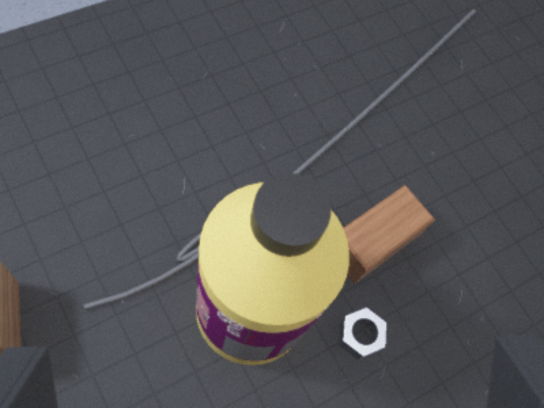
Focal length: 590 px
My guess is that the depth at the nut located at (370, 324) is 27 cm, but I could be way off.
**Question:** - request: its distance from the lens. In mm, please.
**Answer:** Approximately 365 millimeters.

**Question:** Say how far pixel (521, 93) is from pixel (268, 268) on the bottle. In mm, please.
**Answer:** Roughly 319 millimeters in a straight line.

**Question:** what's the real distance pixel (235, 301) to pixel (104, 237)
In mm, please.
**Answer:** The distance is about 152 millimeters.

